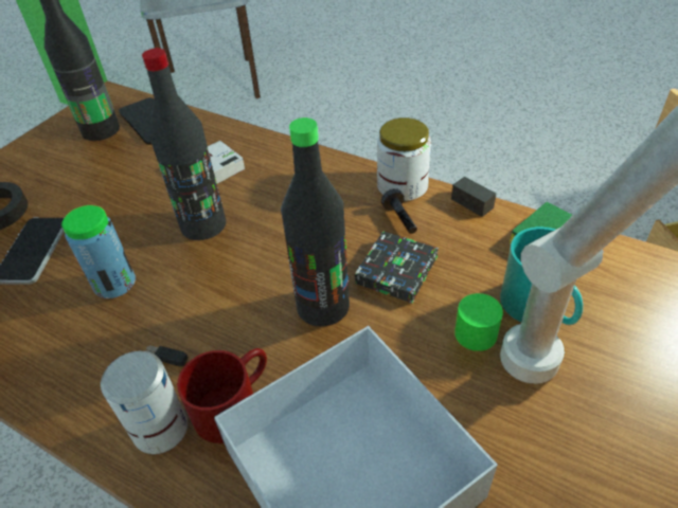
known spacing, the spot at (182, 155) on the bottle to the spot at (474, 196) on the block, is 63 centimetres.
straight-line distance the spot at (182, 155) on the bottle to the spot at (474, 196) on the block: 63 centimetres
